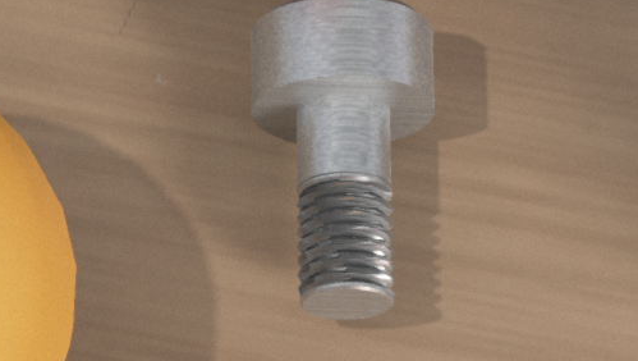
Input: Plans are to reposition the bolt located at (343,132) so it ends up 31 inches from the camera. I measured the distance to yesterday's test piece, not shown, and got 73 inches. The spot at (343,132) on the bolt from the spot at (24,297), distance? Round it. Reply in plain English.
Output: approx 3 inches
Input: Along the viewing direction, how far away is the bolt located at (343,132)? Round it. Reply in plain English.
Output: 28 inches.
